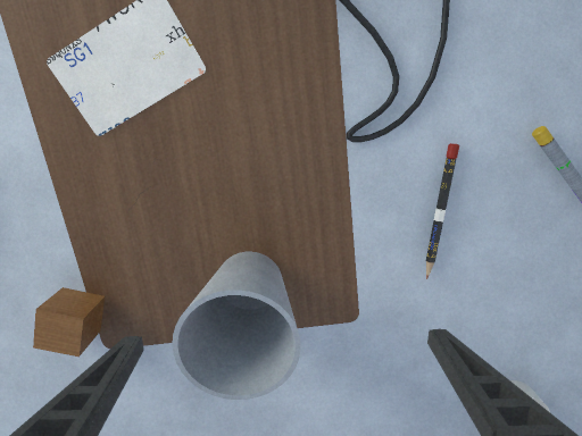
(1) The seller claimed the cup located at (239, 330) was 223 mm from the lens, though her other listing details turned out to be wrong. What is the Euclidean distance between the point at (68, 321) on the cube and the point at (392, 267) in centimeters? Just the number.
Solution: 23.1
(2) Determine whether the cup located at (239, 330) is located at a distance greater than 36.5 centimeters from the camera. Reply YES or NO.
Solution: NO
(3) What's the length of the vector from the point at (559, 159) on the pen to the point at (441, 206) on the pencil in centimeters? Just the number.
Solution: 8.2
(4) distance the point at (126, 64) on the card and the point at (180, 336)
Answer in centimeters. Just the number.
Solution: 17
